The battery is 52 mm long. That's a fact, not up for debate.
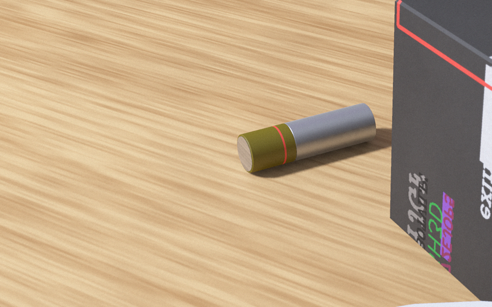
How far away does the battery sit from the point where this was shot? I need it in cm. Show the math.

Physical size = 5.2 cm (your figure)
Endpoints: (238, 155), (374, 118)
Size in pixels = √((374 − 238)² + (155 − 118)²) = 141 px
Focal length ≈ 1220 px
Distance = focal length × physical size ÷ size in pixels = 1220 × 5.2 ÷ 141 = 45.0 cm
